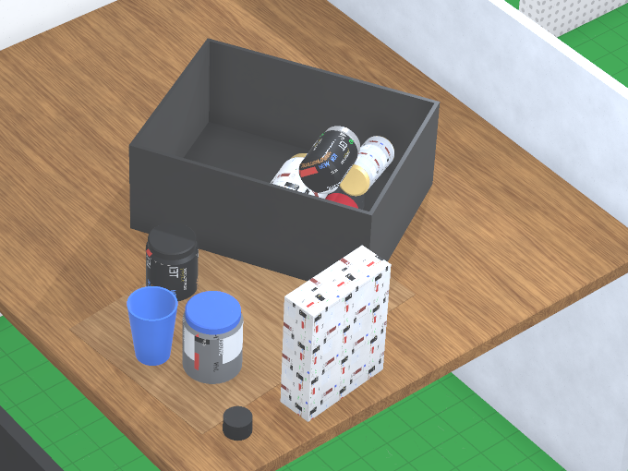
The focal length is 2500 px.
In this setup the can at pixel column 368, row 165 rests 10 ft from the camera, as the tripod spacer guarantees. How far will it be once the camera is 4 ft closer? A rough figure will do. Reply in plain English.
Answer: That would be 6 ft.
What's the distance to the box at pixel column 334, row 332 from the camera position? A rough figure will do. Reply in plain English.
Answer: The depth is 9 ft.
